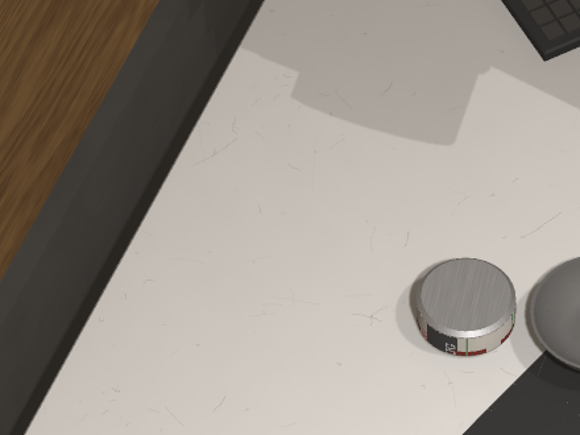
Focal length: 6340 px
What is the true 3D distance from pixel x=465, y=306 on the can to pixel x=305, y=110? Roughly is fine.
1 ft
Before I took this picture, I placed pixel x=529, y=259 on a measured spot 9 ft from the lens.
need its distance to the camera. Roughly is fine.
9 ft
